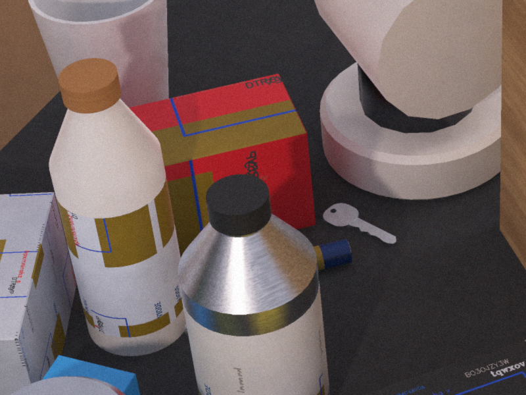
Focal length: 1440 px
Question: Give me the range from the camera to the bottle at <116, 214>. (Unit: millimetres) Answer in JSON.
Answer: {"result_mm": 748}

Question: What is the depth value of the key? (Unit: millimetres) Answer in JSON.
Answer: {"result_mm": 880}

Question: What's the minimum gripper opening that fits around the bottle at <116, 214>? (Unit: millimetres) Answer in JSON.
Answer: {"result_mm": 58}

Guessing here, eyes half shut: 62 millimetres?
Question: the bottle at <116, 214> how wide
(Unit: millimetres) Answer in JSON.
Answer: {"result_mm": 58}

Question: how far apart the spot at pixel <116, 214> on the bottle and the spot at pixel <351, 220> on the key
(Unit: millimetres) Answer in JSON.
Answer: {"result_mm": 185}

